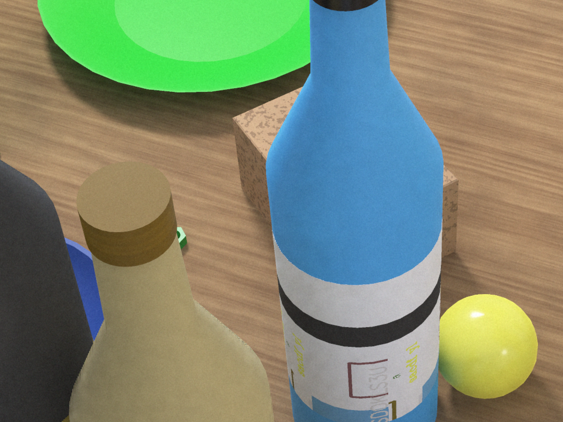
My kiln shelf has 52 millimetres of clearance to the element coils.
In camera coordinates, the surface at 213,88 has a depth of 882 millimetres.
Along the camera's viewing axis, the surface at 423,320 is 652 millimetres out.
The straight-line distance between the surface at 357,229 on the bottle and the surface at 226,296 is 231 millimetres.
